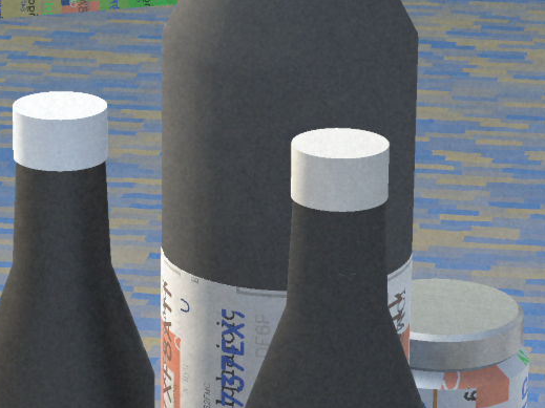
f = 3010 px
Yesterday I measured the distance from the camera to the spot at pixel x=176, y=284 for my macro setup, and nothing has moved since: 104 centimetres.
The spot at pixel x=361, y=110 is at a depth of 100 centimetres.
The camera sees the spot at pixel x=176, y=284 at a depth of 104 centimetres.
